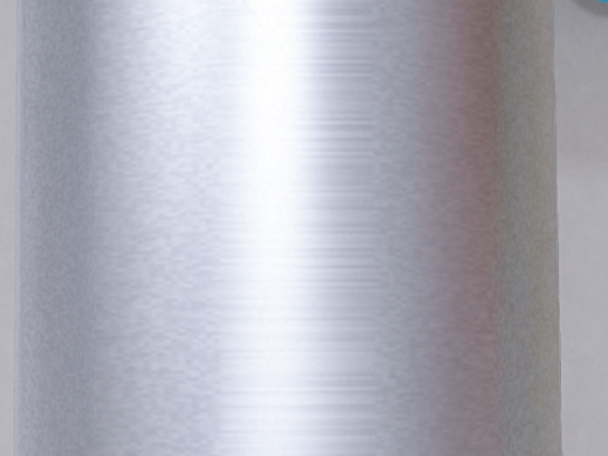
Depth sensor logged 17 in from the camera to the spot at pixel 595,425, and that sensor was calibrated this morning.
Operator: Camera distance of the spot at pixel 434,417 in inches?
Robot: That's 5.2 in.
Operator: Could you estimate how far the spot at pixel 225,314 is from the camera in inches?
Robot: 5.1 in from the camera.
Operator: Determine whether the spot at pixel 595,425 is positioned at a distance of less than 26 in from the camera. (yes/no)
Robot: yes
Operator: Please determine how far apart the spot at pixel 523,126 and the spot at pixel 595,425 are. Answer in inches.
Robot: I get 12 in.
